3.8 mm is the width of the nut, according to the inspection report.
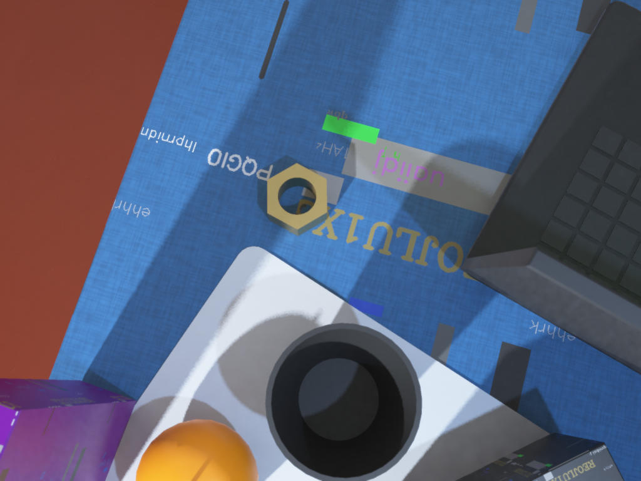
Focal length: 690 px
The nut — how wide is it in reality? That 3.8 mm doesn't fit this picture. I'd estimate 3.8 cm.
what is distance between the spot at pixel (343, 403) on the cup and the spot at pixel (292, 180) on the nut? 14.7 cm.
